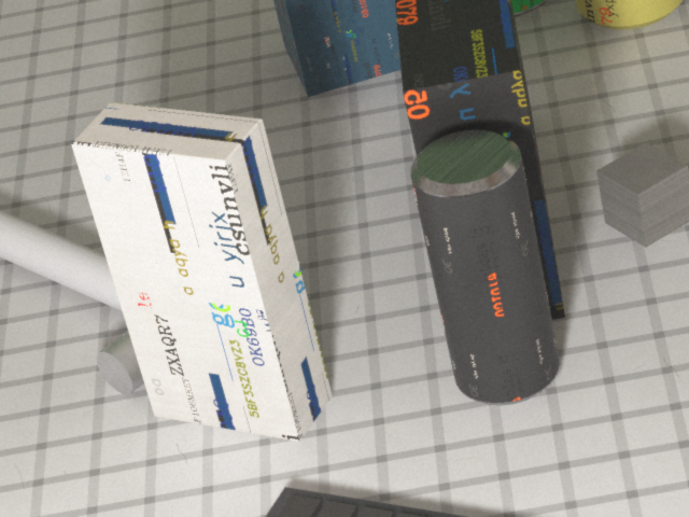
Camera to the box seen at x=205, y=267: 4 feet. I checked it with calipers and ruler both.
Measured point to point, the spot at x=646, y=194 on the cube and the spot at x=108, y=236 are 1 foot apart.
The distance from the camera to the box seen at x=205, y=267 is 4 feet.
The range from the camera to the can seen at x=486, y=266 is 4 feet.
